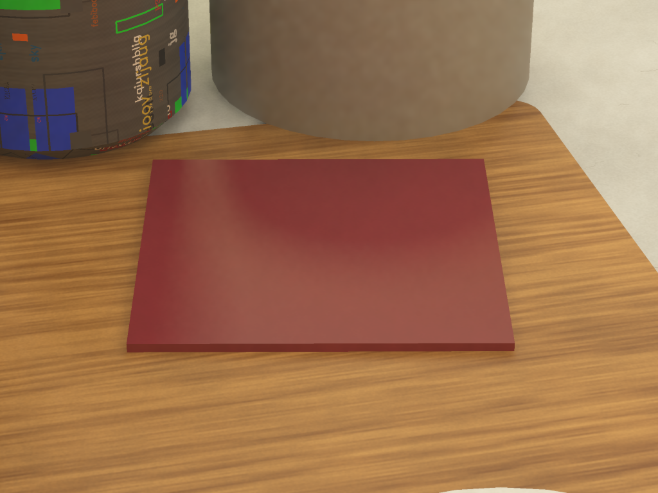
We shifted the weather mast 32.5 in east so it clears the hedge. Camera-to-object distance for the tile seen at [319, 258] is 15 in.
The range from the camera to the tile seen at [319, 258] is 15 in.
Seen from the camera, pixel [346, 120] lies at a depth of 16.8 in.
